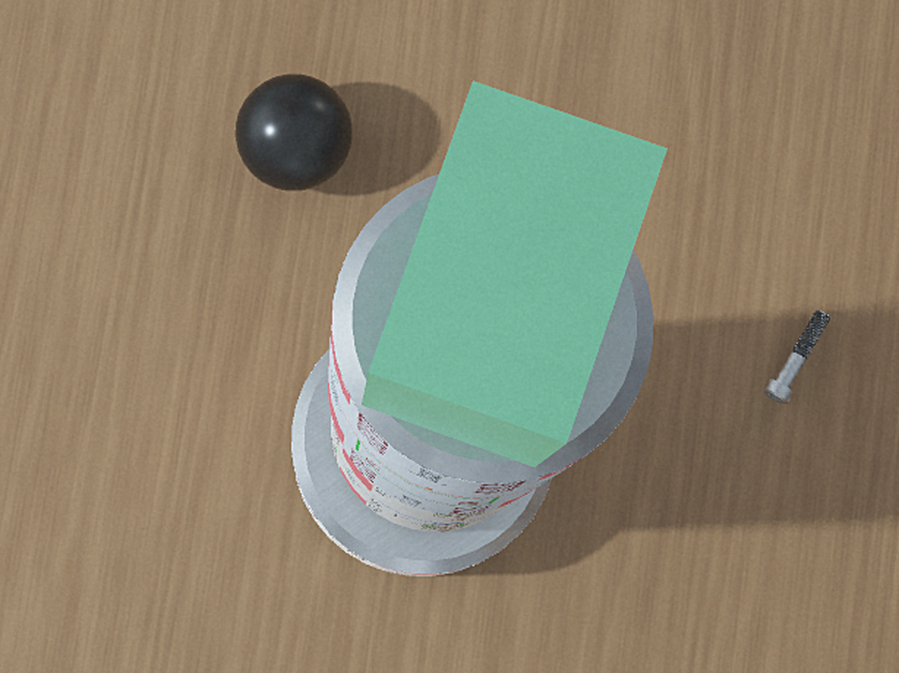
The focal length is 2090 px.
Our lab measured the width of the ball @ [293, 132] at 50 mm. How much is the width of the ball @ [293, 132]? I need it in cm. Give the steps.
Real span ≈ 5.0 cm, as given
So the width is 5.0 cm.
